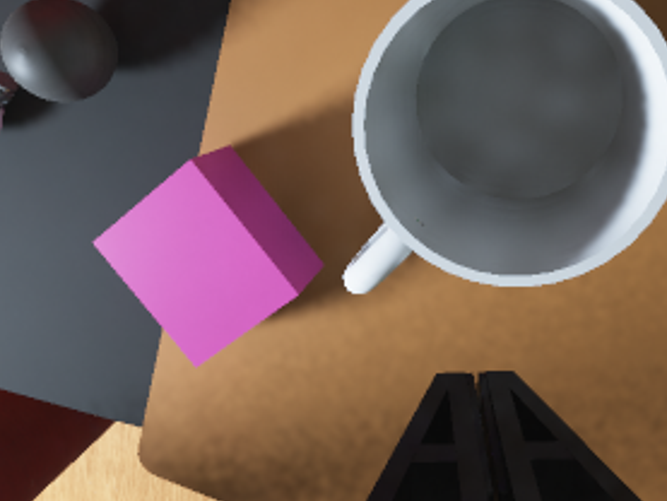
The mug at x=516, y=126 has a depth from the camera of 0.228 meters.
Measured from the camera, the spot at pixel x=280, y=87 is 0.254 meters away.
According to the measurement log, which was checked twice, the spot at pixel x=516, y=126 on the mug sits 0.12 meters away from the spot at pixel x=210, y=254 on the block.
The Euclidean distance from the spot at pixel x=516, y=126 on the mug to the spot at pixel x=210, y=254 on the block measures 0.12 meters.
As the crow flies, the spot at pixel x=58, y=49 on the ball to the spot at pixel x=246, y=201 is 0.082 meters.
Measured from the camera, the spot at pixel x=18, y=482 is 0.428 meters away.
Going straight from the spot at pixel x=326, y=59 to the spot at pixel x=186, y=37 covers 0.057 meters.
